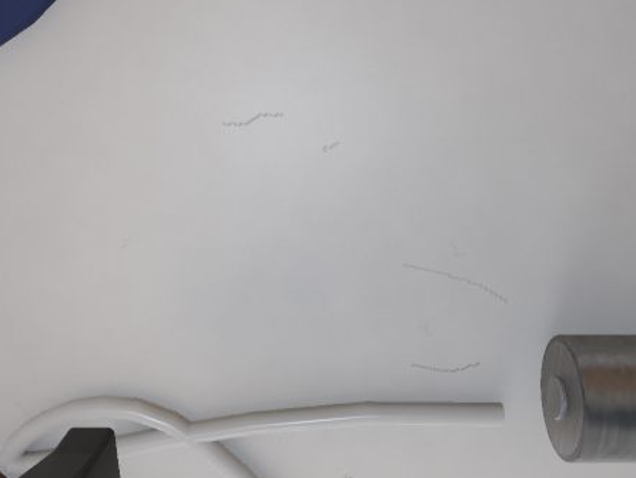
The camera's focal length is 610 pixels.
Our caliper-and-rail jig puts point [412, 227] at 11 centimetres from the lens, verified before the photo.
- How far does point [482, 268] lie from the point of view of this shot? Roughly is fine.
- 11 centimetres
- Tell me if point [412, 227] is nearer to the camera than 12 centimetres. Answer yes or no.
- yes
